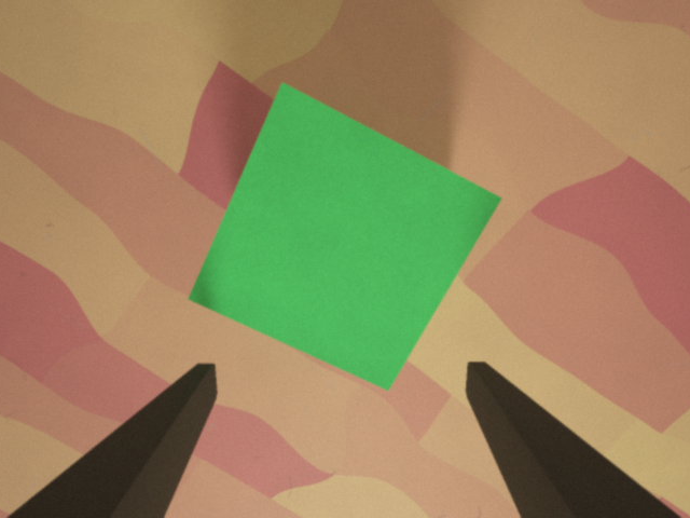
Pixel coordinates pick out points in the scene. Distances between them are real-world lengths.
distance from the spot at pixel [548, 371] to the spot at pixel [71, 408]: 7.3 inches.
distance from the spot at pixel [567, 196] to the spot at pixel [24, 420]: 8.7 inches.
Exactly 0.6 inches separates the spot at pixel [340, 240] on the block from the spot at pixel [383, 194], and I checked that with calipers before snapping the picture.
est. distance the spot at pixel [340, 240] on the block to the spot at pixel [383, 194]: 0.6 inches.
